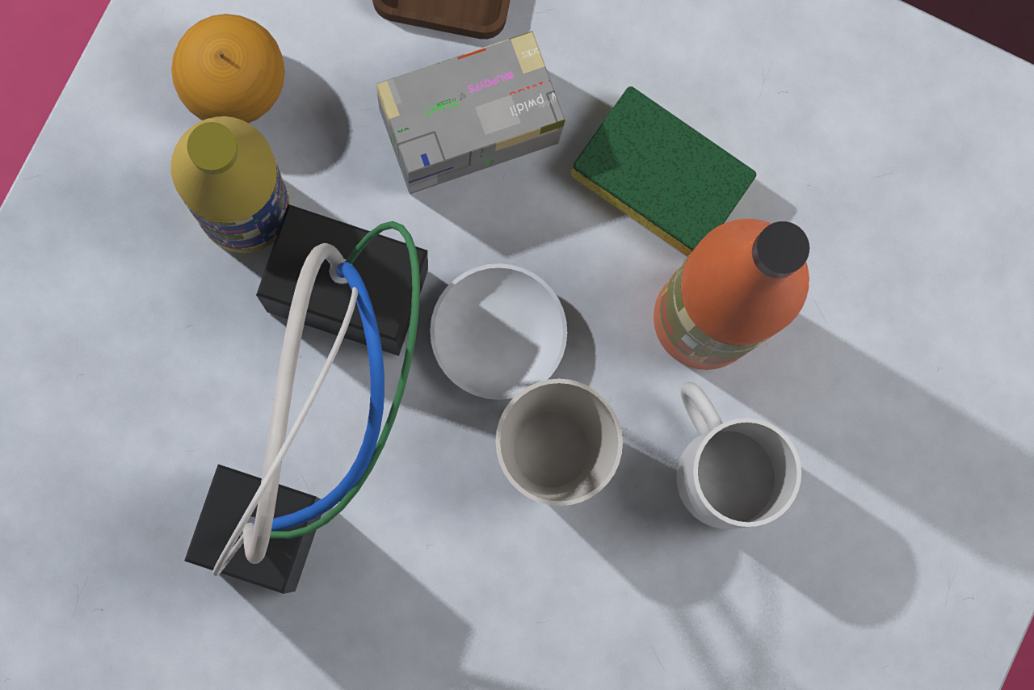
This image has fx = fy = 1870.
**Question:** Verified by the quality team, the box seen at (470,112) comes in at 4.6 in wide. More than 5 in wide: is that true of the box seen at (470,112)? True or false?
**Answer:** False

